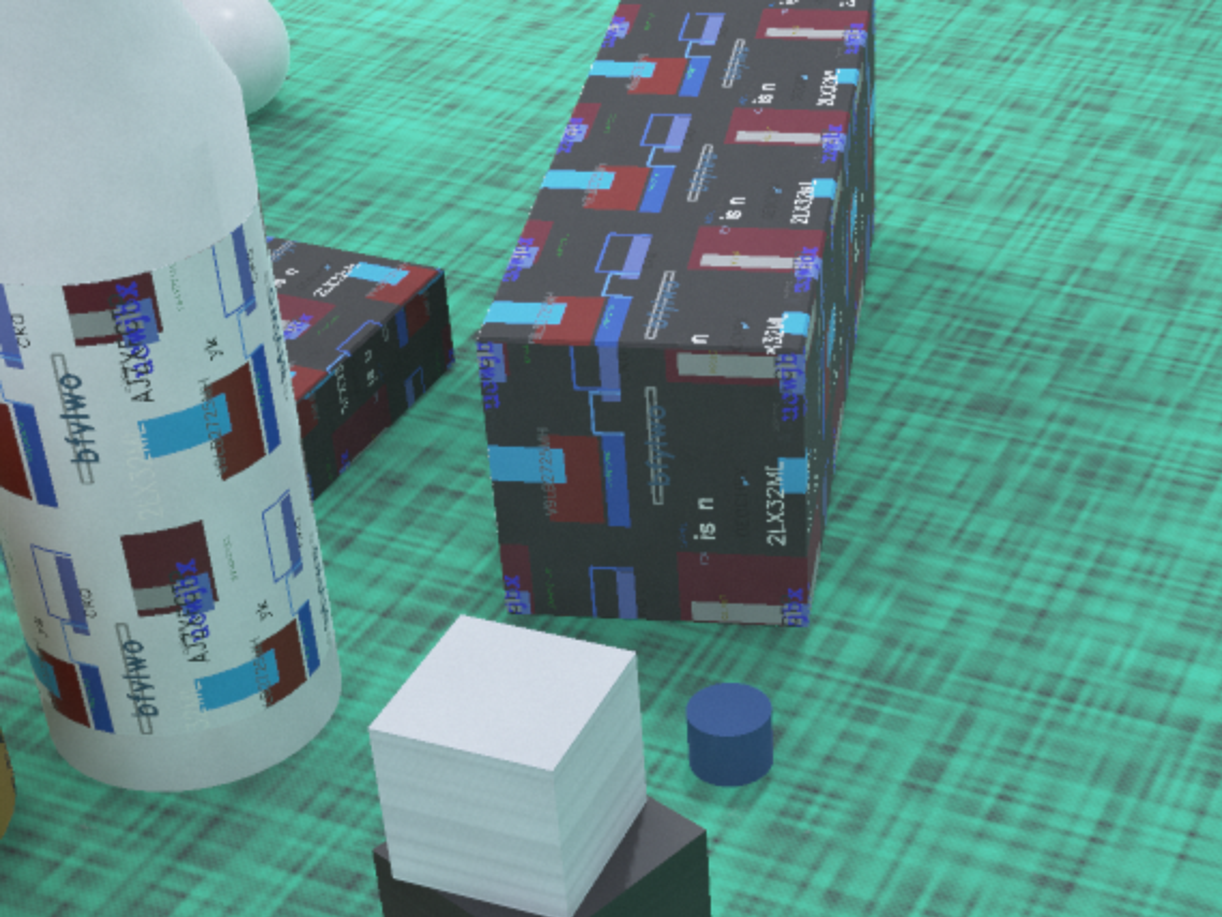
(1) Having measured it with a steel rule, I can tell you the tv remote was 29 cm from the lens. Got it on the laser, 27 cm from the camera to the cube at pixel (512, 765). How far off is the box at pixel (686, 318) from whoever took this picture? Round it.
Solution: 50 cm
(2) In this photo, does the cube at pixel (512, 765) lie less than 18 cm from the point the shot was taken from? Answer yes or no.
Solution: No
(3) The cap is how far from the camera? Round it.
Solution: 48 cm
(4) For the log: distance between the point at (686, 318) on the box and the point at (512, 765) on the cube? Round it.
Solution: 25 cm
